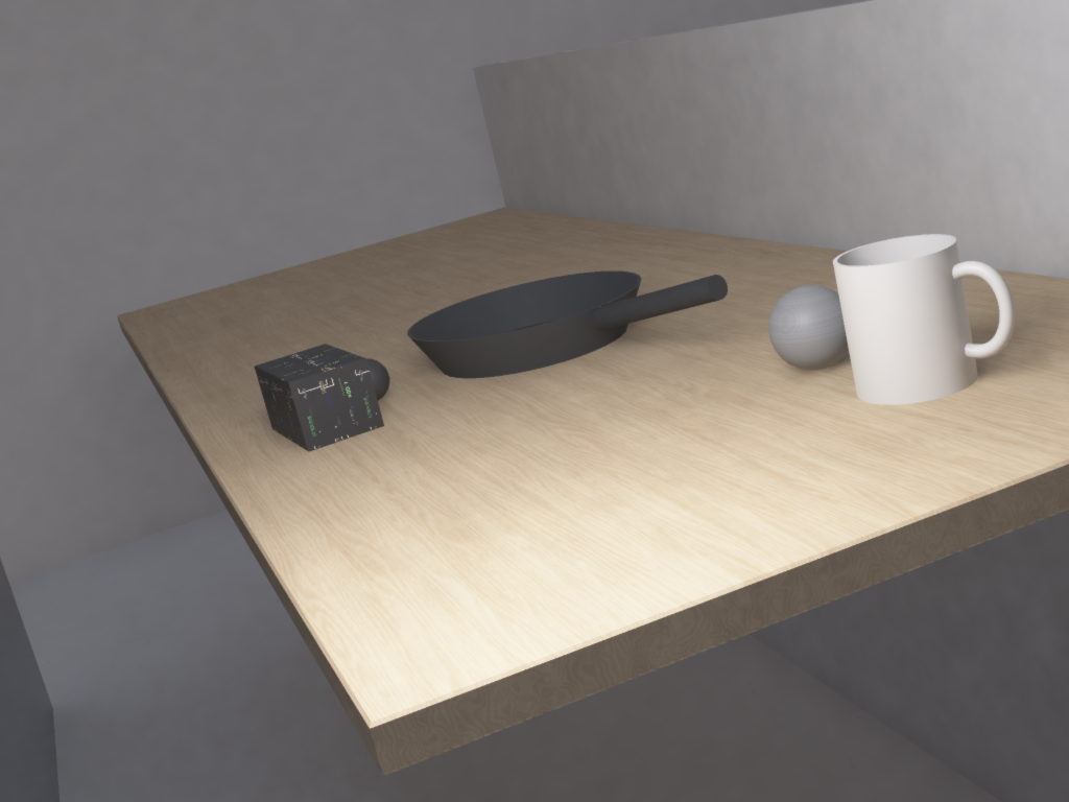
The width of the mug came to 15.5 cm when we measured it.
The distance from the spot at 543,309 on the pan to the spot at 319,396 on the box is 49.4 cm.
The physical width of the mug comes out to 15.5 cm.
